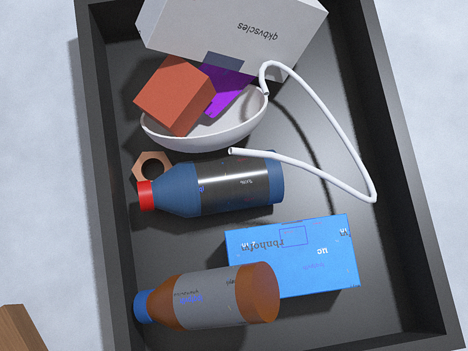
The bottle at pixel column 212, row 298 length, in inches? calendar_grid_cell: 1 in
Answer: Roughly 5.2 in
